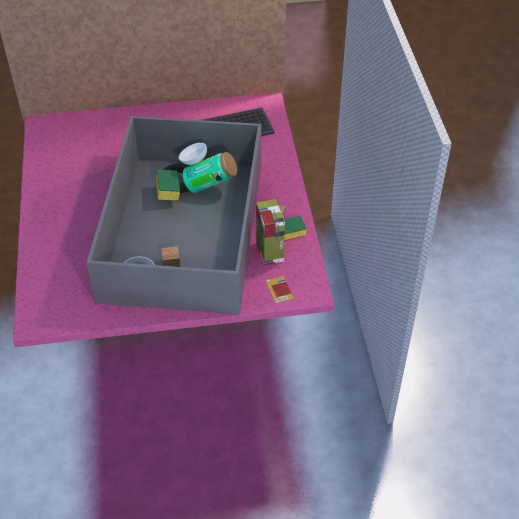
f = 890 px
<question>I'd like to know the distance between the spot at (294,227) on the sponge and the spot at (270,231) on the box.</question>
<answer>It's about 17 cm.</answer>
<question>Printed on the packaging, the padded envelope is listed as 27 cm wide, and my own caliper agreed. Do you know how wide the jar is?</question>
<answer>Probably around 8 cm.</answer>
